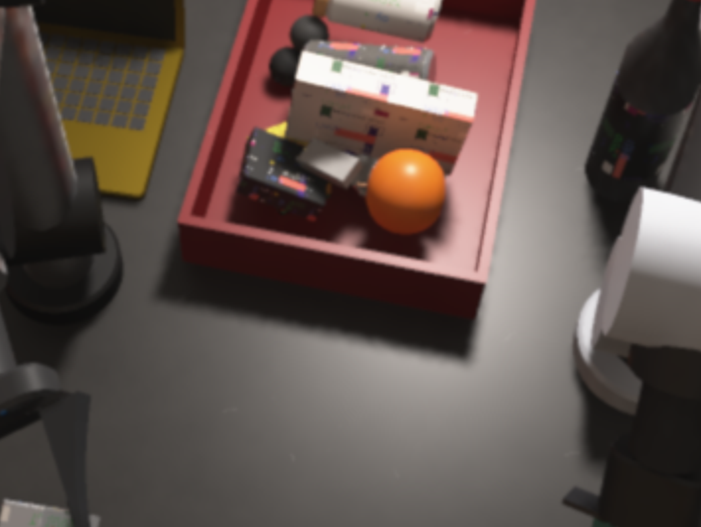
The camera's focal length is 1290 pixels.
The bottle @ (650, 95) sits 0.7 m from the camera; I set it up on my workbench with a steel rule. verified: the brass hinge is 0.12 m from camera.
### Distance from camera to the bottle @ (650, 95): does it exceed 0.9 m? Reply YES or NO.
NO.

